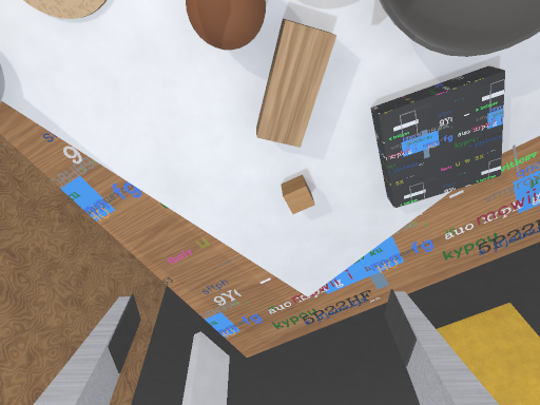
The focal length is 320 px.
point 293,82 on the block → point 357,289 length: 295 mm.
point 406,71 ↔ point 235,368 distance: 2189 mm.
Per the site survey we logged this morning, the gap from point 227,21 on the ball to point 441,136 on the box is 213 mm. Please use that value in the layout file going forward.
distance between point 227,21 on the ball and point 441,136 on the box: 213 mm.
